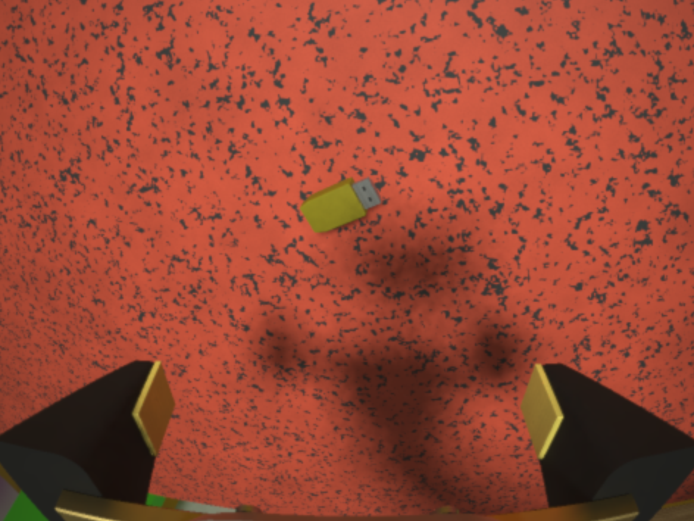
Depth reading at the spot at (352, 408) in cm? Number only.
31.9
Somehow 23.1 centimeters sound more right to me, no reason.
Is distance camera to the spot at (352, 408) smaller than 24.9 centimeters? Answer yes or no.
no
